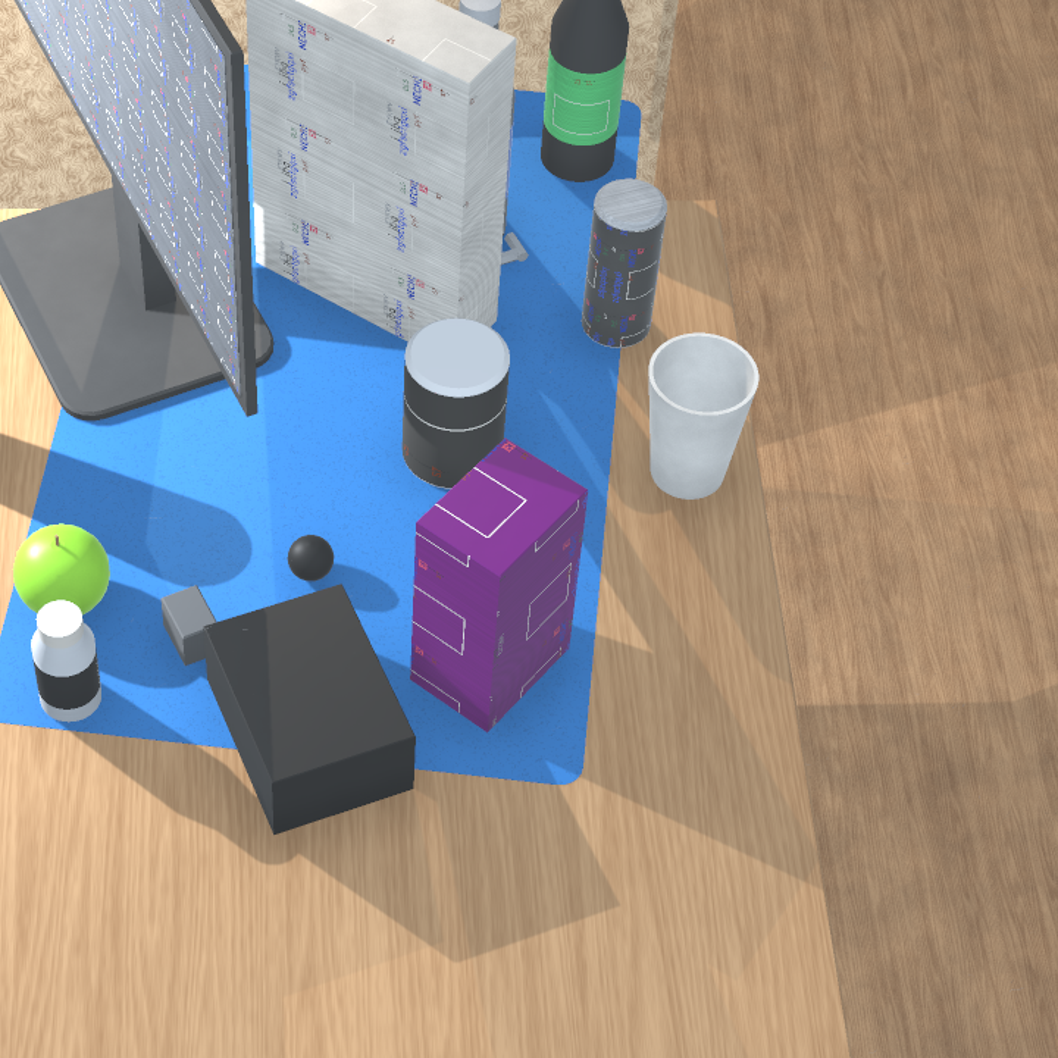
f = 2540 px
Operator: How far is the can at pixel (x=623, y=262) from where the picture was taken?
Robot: 186 cm
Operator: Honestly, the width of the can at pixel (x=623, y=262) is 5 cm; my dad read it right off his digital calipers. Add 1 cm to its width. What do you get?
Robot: 6 cm
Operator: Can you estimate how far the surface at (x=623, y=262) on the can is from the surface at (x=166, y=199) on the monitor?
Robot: 34 cm
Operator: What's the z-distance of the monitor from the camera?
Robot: 166 cm
